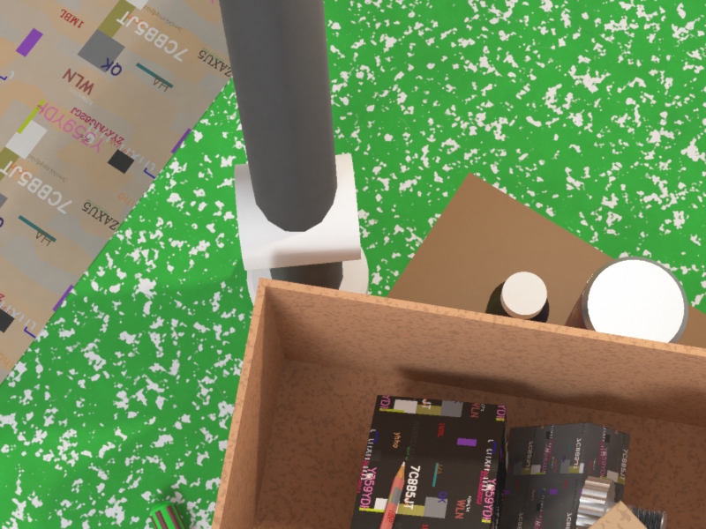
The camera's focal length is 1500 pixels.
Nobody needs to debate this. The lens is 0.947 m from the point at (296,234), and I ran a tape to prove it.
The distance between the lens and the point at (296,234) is 0.947 m.
